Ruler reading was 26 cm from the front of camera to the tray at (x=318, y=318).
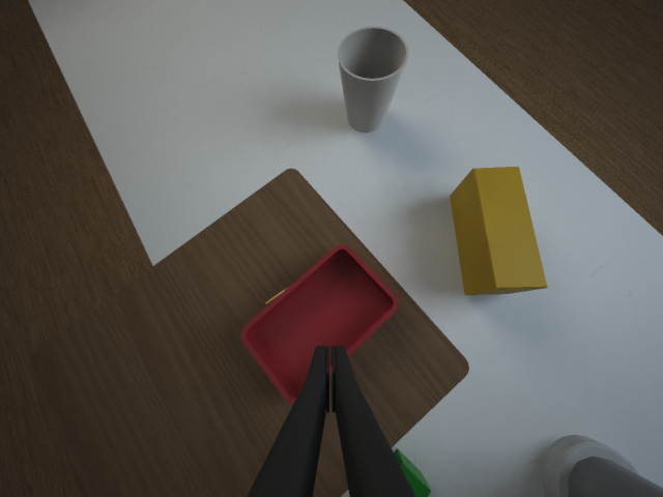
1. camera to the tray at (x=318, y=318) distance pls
26 cm
